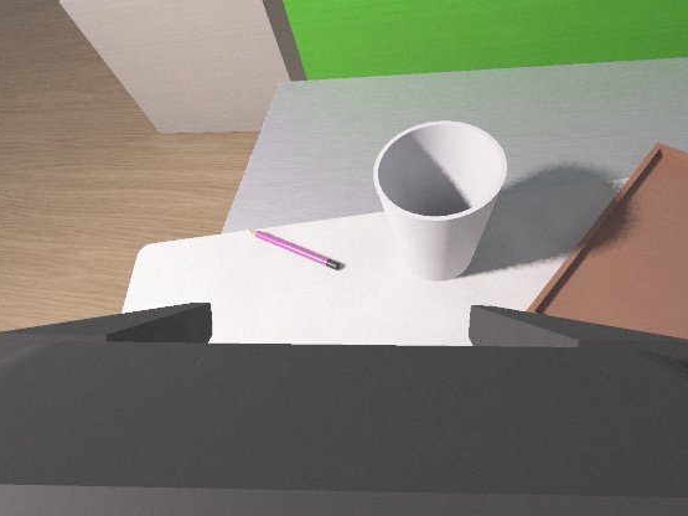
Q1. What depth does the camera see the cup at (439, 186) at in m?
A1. 0.321 meters

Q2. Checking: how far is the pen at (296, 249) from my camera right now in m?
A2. 0.368 meters

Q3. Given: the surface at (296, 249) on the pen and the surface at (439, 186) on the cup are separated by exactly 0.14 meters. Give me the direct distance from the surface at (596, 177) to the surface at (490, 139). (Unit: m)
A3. 0.16 meters

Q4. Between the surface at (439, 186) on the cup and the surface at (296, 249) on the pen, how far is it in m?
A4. 0.14 meters

